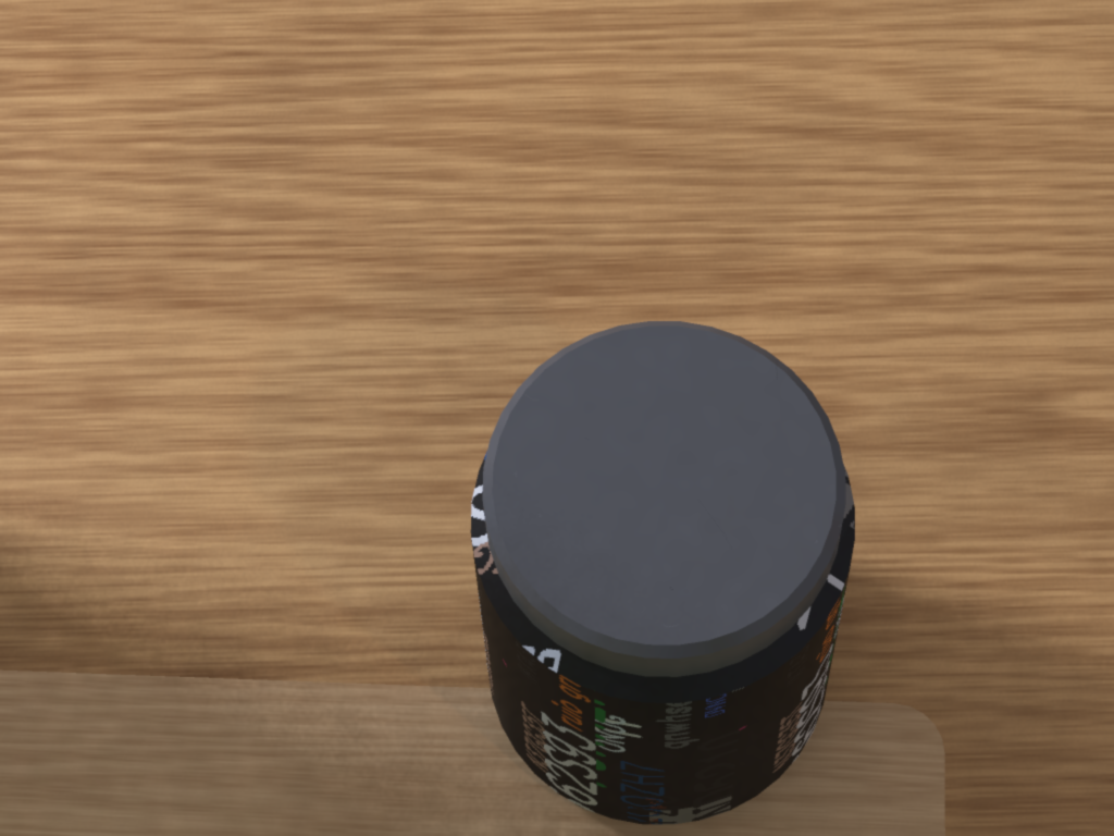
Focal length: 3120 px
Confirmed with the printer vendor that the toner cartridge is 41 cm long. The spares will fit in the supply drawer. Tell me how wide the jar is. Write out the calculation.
Distance ≈ 61.5 cm
Endpoints: (475, 573), (849, 573)
Span in the image = 849 − 475 = 374 px
Actual span = distance × span in the image ÷ focal length = 61.5 × 374 ÷ 3120 = 7.4 cm
